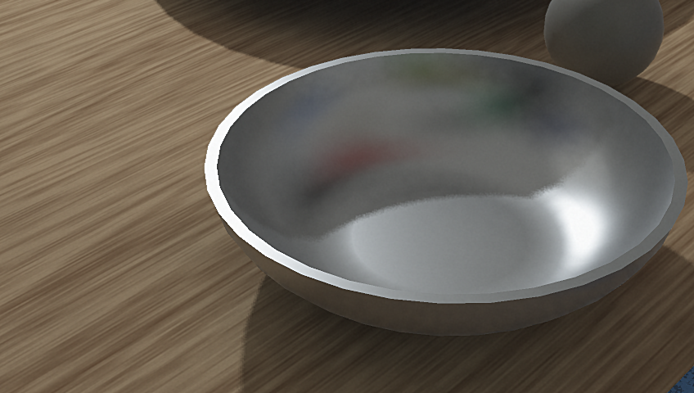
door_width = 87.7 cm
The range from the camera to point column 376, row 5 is 42 cm.
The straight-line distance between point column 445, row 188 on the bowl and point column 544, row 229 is 3.2 cm.
